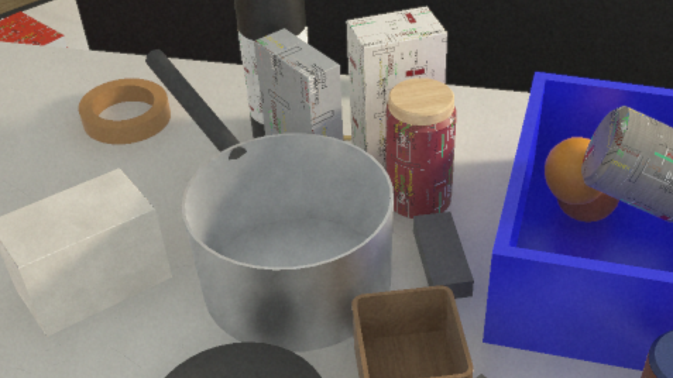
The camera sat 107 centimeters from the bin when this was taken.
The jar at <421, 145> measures 9 centimeters across.
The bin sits 107 centimeters from the camera.
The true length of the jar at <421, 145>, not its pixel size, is 18 centimeters.
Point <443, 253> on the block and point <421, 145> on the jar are 14 centimeters apart.
